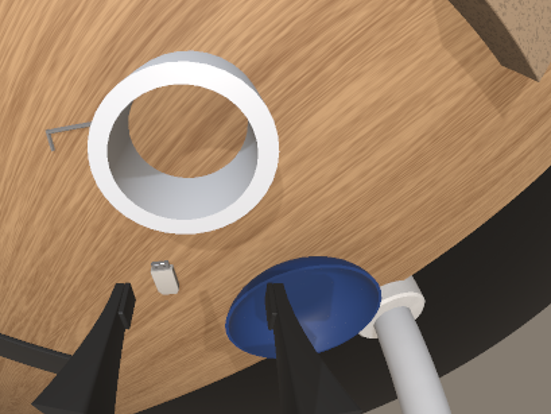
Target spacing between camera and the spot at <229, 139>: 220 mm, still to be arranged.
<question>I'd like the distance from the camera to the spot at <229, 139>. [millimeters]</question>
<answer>195 mm.</answer>
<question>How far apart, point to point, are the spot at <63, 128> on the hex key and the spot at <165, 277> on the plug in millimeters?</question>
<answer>148 mm.</answer>
